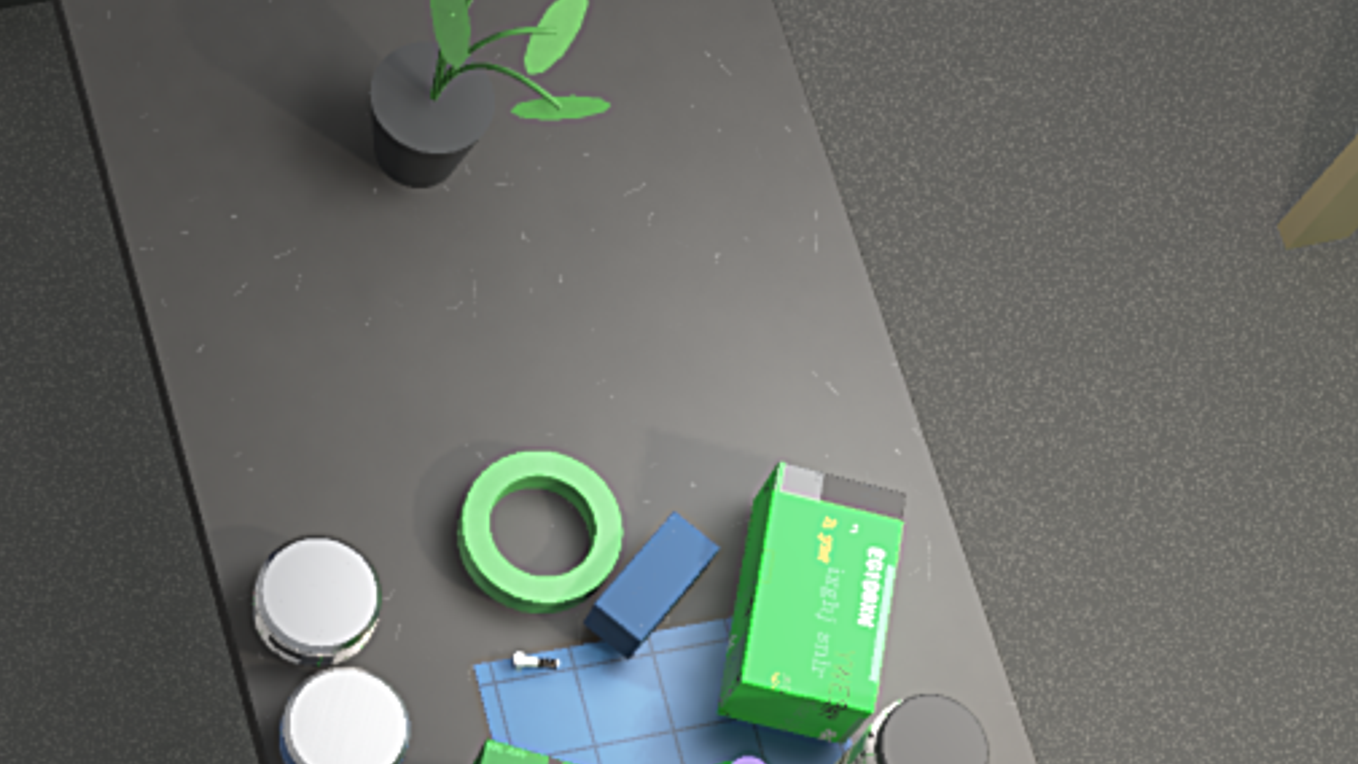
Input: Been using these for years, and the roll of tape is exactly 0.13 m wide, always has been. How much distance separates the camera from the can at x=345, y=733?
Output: 2.4 m
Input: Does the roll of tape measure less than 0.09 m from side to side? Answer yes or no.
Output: no
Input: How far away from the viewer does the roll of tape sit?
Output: 2.53 m
